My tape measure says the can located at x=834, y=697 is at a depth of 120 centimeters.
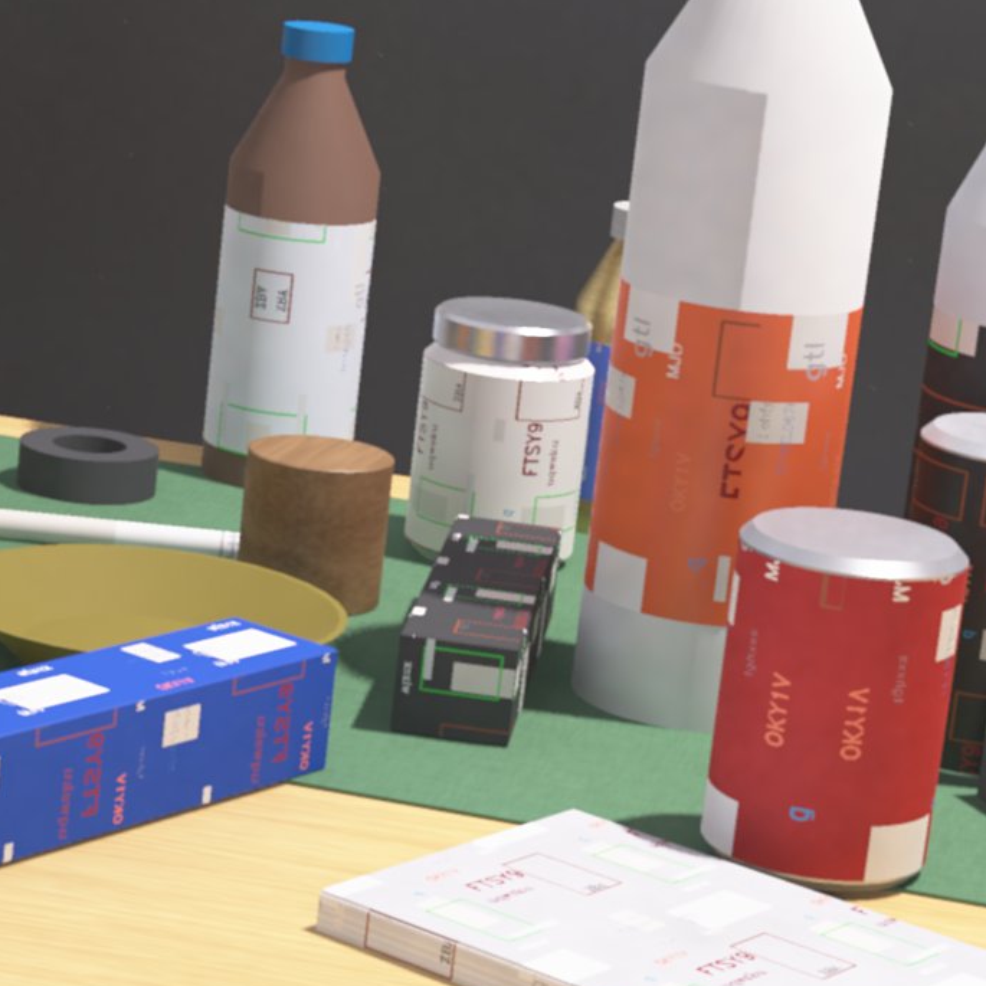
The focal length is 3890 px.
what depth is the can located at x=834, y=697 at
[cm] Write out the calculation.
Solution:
Distance = 120.0 cm (as stated)
So the depth is 120.0 cm.
